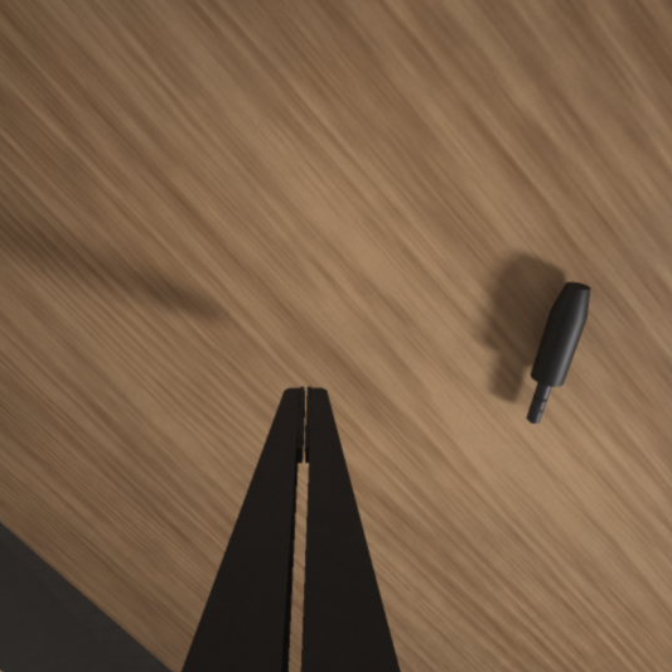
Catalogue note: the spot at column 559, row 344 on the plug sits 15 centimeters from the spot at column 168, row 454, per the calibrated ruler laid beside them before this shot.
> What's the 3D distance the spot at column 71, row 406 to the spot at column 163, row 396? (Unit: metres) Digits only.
0.052
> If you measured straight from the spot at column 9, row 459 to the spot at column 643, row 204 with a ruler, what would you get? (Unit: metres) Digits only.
0.279
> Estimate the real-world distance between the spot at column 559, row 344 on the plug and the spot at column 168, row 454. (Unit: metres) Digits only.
0.15
